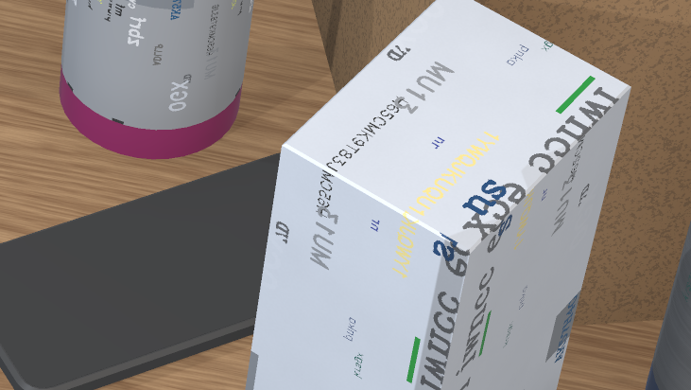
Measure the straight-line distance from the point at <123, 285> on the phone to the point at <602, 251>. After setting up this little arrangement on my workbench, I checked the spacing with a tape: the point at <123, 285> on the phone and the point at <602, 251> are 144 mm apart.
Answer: 144 mm
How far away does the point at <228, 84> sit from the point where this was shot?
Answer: About 1104 mm
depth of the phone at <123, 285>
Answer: About 1063 mm
